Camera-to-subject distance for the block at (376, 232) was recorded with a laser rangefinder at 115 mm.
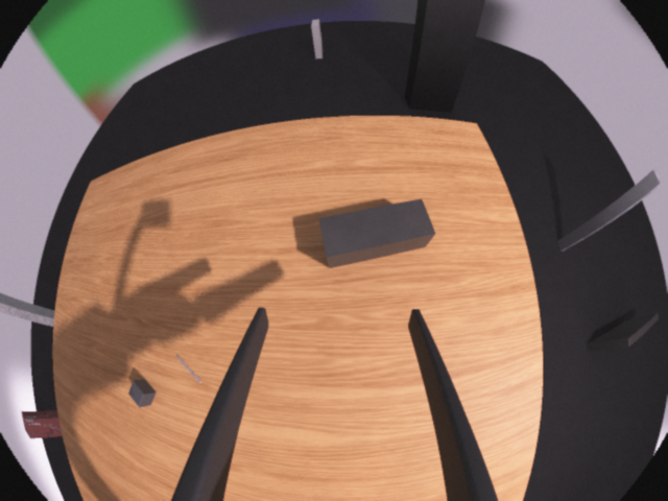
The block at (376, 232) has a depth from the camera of 115 mm.
